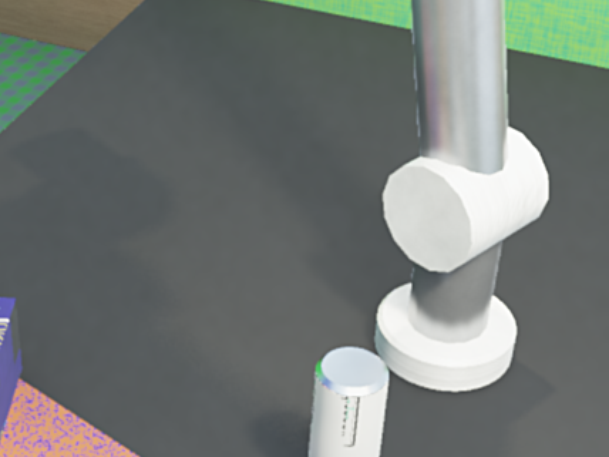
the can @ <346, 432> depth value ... 960 mm
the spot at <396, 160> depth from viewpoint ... 1458 mm
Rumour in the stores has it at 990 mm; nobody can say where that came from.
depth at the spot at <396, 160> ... 1458 mm
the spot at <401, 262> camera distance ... 1300 mm
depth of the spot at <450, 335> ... 1140 mm
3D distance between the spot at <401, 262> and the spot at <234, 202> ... 192 mm
